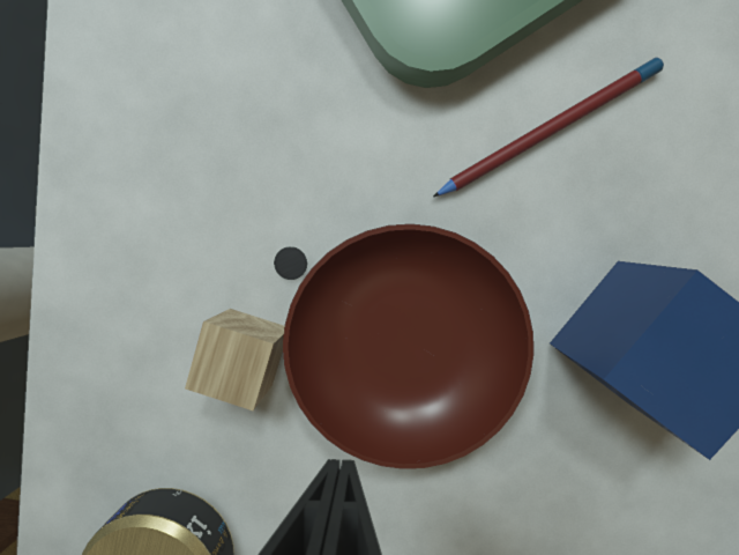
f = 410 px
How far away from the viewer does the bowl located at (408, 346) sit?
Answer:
0.254 meters
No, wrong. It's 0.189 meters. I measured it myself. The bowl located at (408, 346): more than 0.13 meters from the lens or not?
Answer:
yes
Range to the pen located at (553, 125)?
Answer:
0.174 meters
